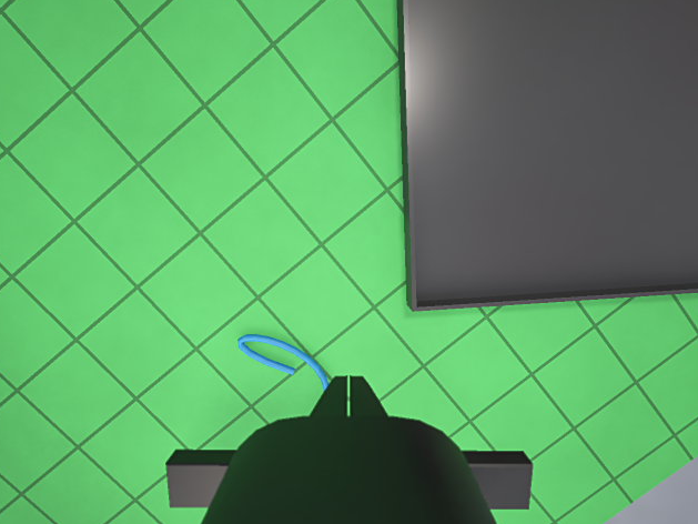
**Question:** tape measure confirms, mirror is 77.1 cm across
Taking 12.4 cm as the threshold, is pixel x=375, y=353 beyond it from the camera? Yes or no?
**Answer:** yes

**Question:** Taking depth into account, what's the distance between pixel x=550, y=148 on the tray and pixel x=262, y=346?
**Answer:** 22.8 cm

